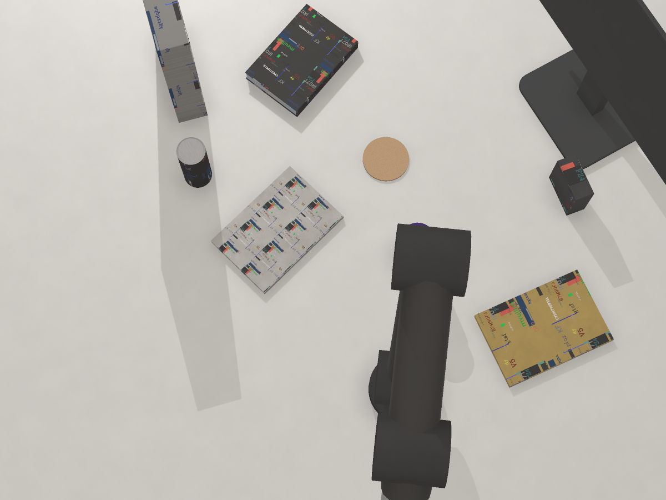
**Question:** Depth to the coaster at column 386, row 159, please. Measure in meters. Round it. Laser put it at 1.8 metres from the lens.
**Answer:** From what you told me, 1.8 metres.

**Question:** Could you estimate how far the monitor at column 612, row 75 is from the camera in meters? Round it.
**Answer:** That's 1.7 metres.

